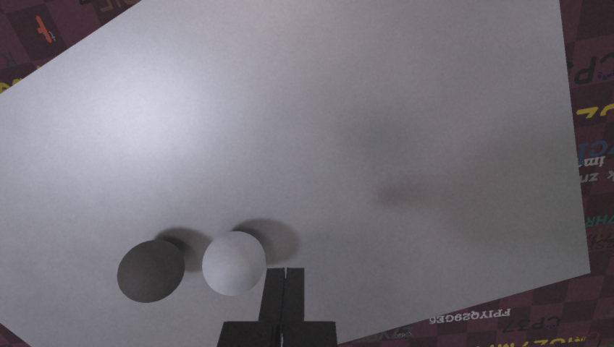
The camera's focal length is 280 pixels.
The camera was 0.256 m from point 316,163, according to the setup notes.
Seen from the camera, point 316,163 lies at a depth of 0.256 m.
